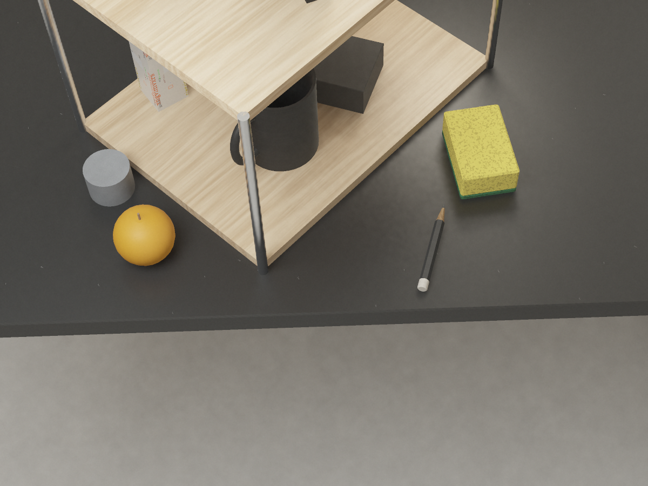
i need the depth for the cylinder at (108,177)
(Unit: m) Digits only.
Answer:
1.29
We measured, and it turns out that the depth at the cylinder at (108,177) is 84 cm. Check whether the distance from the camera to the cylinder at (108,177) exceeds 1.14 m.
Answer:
No.
